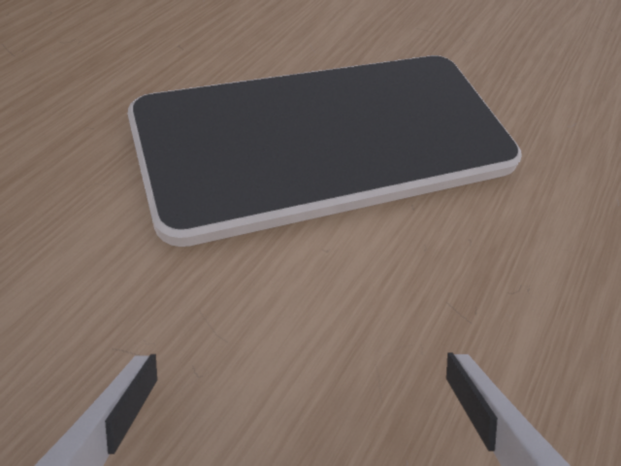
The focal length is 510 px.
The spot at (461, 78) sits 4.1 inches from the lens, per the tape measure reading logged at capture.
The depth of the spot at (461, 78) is 4.1 inches.
